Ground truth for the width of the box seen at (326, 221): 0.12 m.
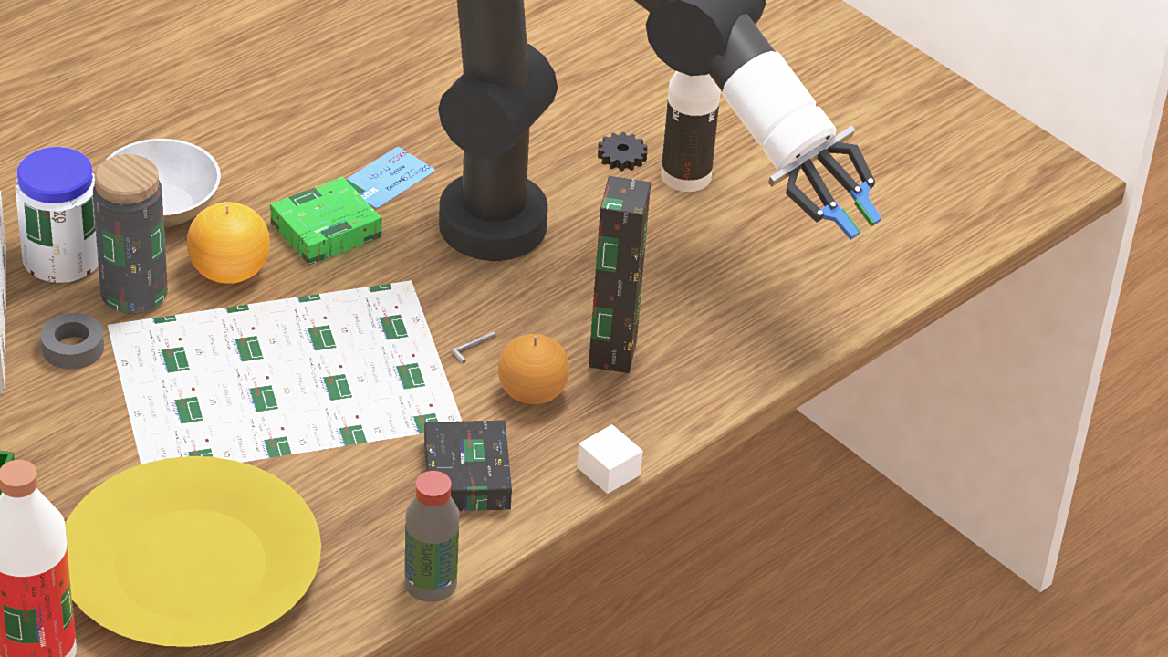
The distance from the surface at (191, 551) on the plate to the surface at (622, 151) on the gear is 0.92 m.
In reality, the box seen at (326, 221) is 0.12 m wide.
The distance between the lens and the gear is 4.01 m.
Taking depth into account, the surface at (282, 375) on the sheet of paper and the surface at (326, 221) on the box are 0.27 m apart.
